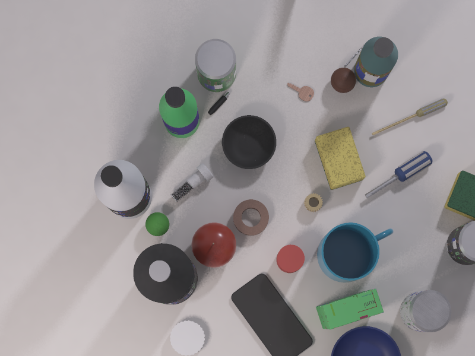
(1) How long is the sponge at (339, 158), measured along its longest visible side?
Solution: 0.09 m.
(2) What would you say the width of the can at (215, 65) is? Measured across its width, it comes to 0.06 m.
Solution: 0.06 m.
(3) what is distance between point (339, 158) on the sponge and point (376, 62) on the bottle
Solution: 0.17 m.
